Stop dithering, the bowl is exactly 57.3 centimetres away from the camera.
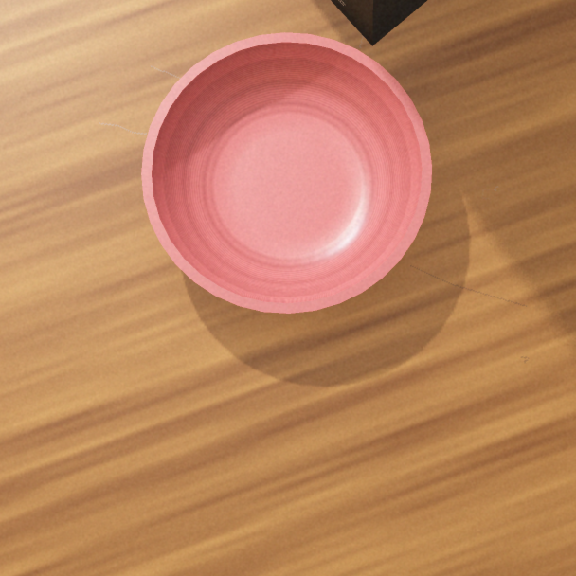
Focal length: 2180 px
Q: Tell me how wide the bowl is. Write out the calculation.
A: Depth: about 57.3 cm (your figure)
Edge pixels: (185, 274), (387, 72)
Apparent size = sqrt((387 - 185)^2 + (274 - 72)^2) = 286 px
True size = depth * apparent size / focal length = 57.3 * 286 / 2180 = 7.5 cm
